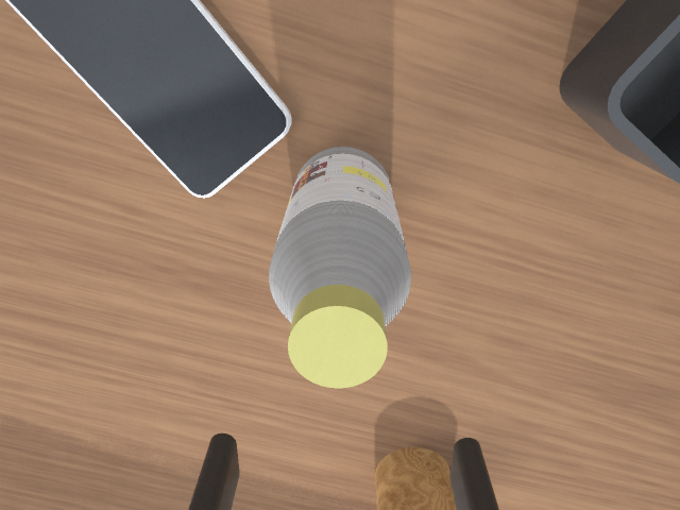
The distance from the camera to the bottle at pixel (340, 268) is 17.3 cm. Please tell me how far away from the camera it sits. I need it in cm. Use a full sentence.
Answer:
Along the camera's viewing axis, the bottle at pixel (340, 268) is 17.3 cm out.
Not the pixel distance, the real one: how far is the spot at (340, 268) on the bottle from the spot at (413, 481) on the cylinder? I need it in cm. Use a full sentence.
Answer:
The direct distance between the spot at (340, 268) on the bottle and the spot at (413, 481) on the cylinder works out to 23.2 cm.
